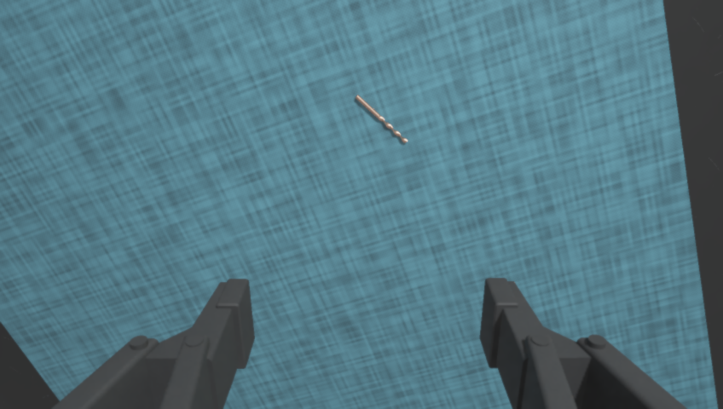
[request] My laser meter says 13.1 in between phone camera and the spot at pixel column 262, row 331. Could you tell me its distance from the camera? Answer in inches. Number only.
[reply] 13.1
